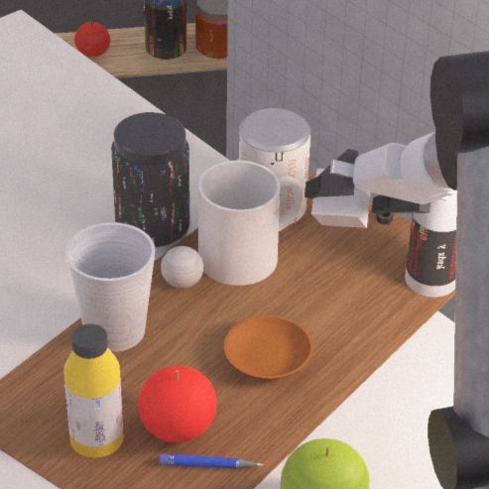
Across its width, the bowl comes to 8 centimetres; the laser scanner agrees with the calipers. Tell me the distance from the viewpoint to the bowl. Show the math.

True span = 8.0 cm (your figure)
Edge pixels: (224, 347), (312, 347)
Span in the image = 312 − 224 = 88 px
Focal length ≈ 1550 px
Distance = focal length × true span ÷ span in the image = 1550 × 8.0 ÷ 88 = 140.9 cm
